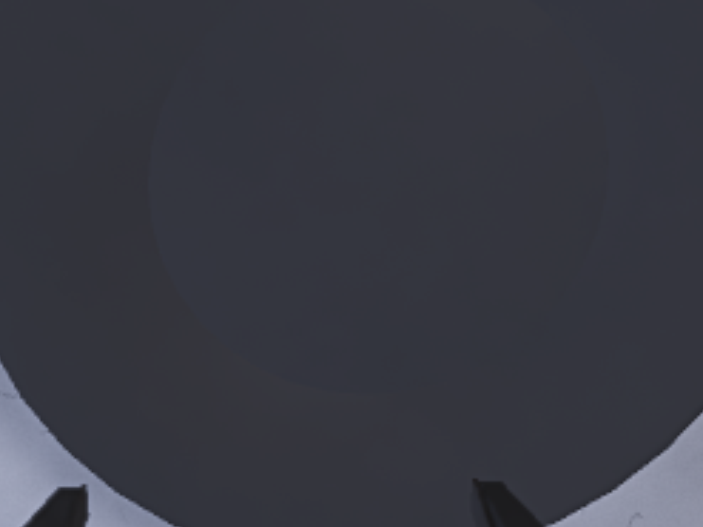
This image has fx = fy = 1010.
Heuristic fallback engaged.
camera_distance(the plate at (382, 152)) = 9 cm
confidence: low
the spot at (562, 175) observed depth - 26 cm
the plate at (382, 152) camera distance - 25 cm
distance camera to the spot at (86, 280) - 24 cm
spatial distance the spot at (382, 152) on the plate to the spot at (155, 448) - 10 cm
